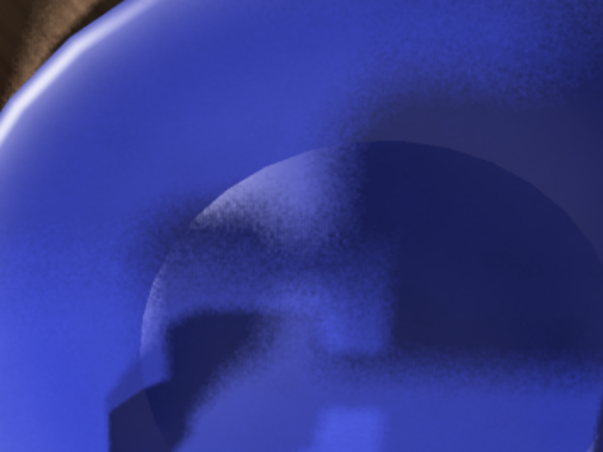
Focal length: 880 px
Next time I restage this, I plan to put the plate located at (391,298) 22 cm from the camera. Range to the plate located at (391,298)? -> 15.9 cm
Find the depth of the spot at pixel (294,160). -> 14.9 cm
